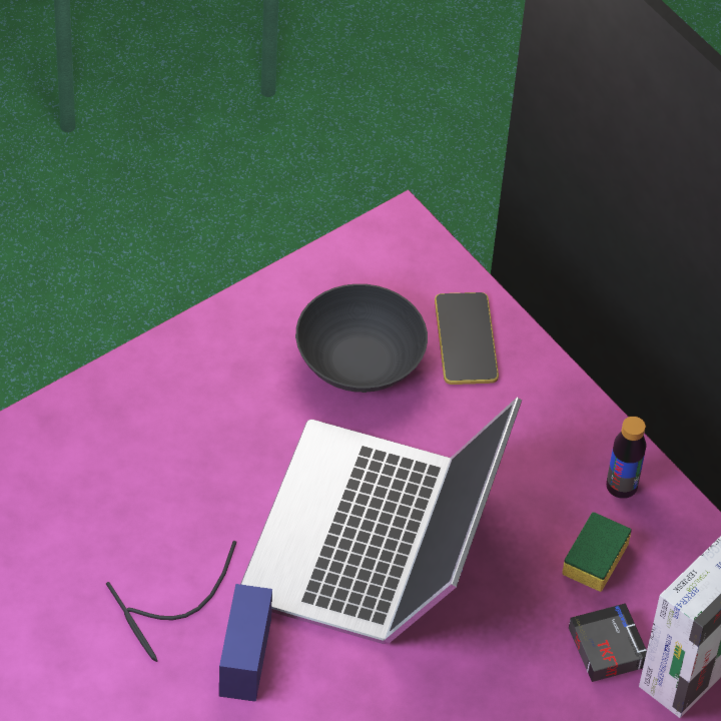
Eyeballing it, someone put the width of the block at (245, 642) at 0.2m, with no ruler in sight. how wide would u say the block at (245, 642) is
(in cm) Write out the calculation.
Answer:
Distance ≈ 374.1 cm
Edge pixels: (224, 638), (265, 646)
Size in pixels = √((265 - 224)² + (646 - 638)²) = 42 px
Focal length ≈ 2980 px
Physical size = distance · size in pixels / focal length = 374.1 · 42 / 2980 = 5.3 cm
